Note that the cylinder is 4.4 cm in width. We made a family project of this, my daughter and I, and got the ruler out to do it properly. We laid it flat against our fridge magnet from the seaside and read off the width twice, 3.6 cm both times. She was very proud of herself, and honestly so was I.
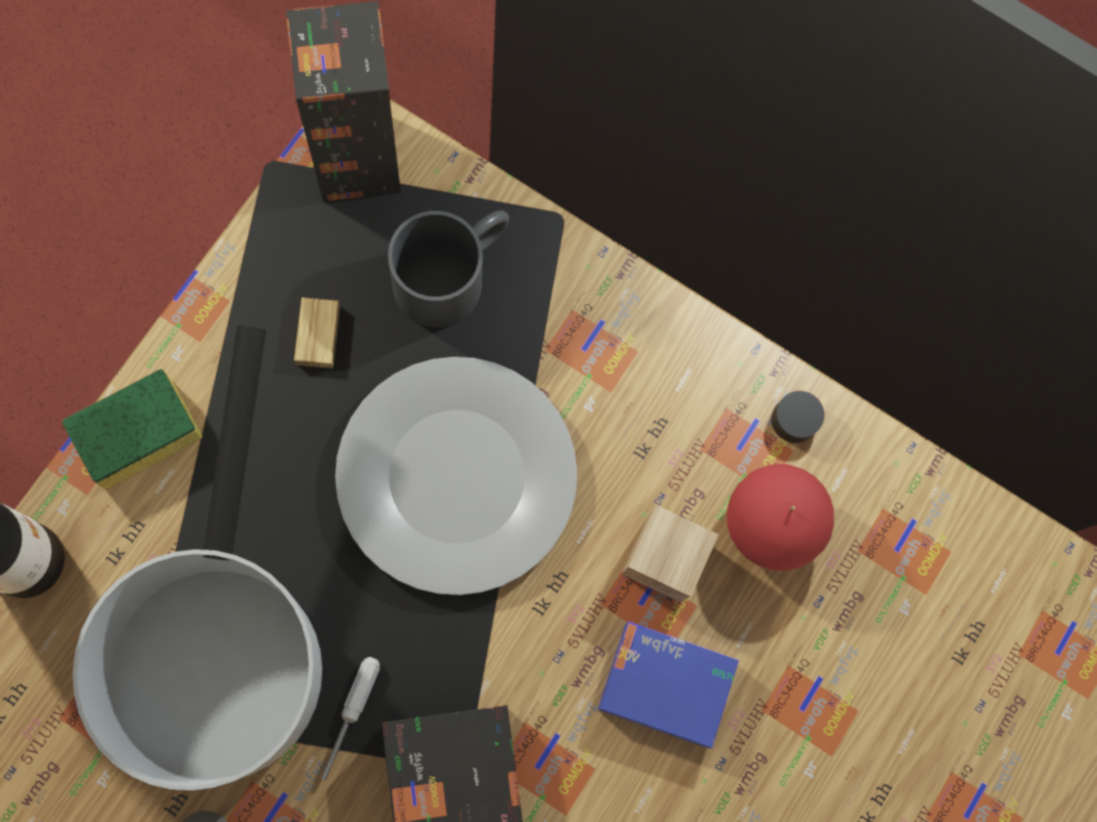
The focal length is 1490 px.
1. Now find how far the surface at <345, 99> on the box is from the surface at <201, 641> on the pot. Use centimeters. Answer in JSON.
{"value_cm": 42.9}
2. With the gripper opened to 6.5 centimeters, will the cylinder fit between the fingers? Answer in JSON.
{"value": true}
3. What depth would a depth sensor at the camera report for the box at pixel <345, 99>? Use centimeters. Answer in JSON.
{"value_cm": 104.7}
